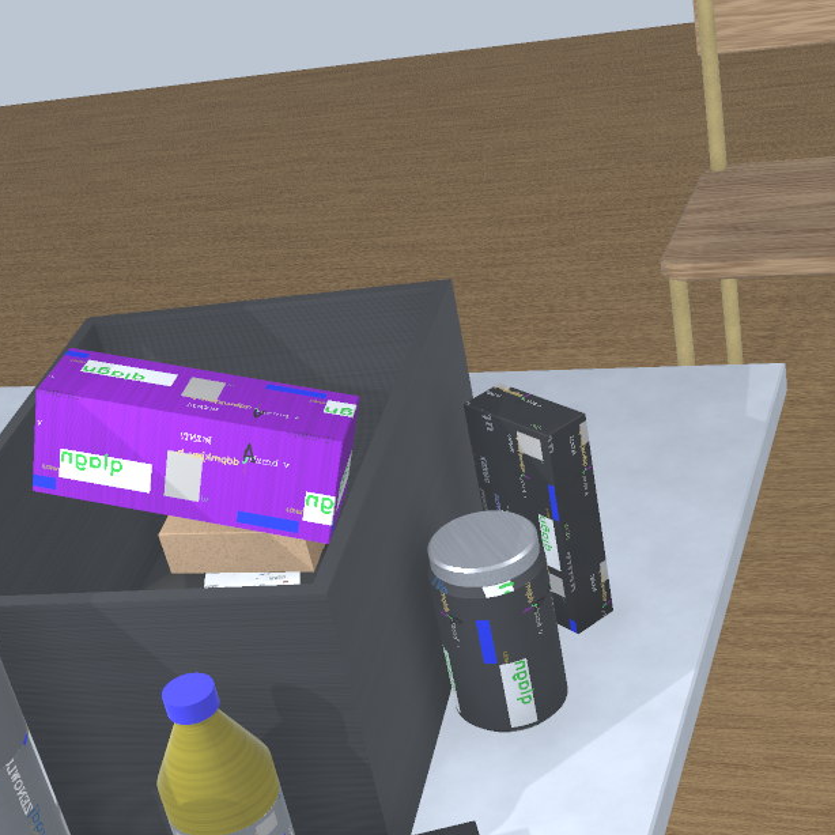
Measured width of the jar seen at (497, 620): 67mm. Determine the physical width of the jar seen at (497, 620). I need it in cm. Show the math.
True size = 6.7 cm, as given
So the width is 6.7 cm.
